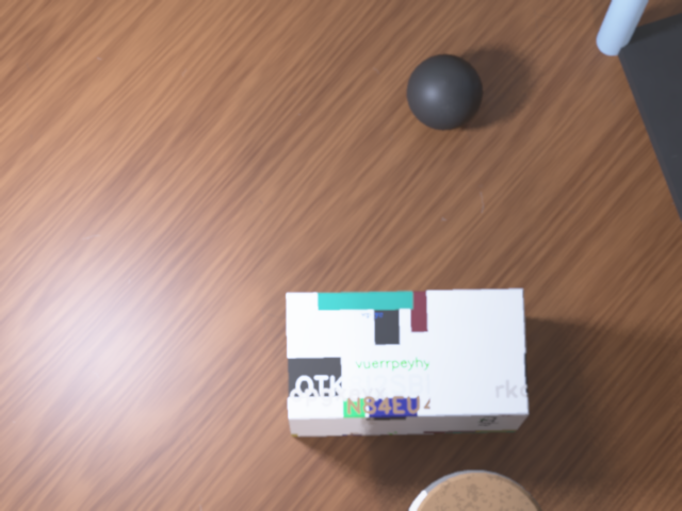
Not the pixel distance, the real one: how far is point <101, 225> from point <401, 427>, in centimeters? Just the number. 20.6
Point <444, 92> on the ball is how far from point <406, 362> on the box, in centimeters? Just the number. 16
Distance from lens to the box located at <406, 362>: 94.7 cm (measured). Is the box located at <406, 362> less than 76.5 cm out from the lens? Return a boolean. False
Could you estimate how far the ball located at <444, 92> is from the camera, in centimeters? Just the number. 101.1
